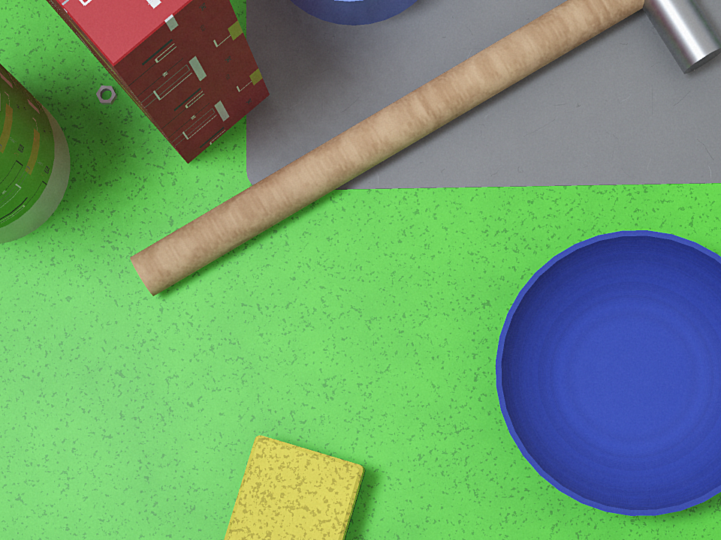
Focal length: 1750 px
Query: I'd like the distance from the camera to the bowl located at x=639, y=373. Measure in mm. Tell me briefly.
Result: Roughly 944 millimeters.
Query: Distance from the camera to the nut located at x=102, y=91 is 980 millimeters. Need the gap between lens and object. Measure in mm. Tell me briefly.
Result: The camera is 980 millimeters from the nut located at x=102, y=91.
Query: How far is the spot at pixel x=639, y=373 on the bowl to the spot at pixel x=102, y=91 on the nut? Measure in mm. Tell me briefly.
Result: It comes to 335 millimeters.
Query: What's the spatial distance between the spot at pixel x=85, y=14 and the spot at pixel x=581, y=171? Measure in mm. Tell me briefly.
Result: I get 322 millimeters.
